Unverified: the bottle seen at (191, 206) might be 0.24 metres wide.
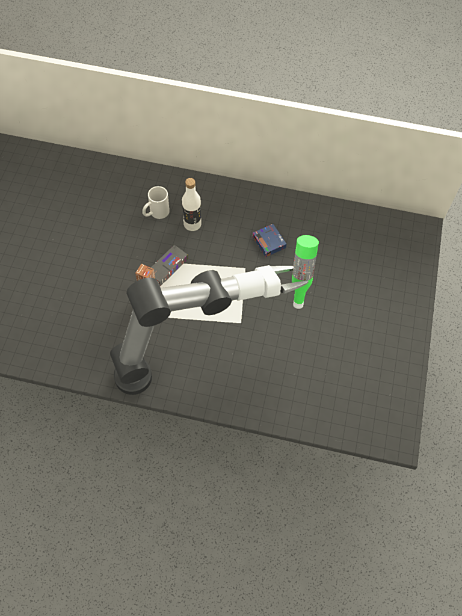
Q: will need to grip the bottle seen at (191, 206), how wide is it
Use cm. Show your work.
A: Depth ~ 228.6 cm
Edge pixels: (182, 204), (200, 204)
Apparent span = 200 - 182 = 18 px
Focal length ~ 700 px
Real span = depth * apparent span / focal length = 228.6 * 18 / 700 = 5.9 cm
